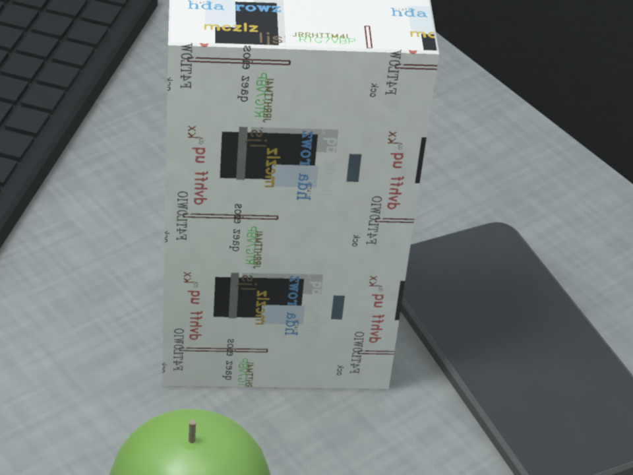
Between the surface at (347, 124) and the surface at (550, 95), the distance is 0.75 metres.
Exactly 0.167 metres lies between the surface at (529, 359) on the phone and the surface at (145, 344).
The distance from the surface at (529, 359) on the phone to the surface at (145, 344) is 0.167 metres.
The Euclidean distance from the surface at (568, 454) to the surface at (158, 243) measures 0.215 metres.
